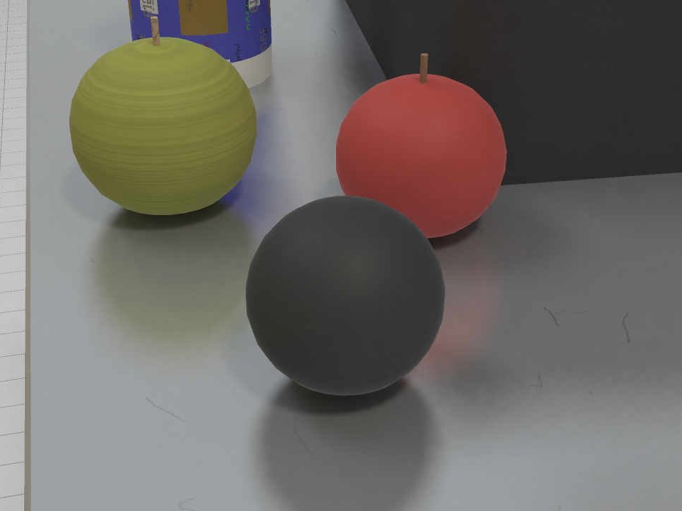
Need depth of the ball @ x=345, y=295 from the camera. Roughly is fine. 27 cm.
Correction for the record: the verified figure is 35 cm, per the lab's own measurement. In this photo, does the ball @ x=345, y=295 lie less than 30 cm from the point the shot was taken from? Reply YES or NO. NO
